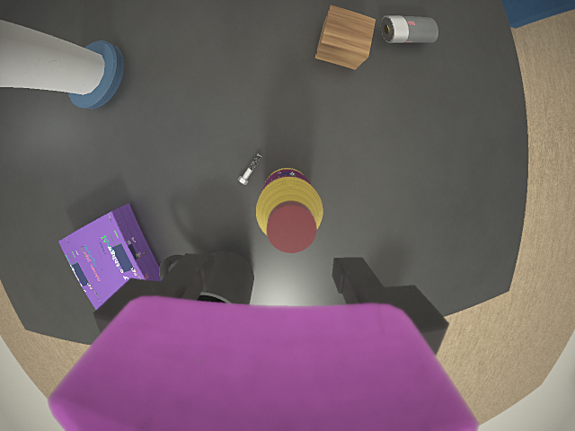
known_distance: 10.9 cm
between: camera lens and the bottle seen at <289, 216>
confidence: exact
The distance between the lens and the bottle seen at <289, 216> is 10.9 cm.
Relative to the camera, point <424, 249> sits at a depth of 22.3 cm.
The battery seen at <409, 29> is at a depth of 14.6 cm.
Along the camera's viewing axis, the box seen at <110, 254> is 18.6 cm out.
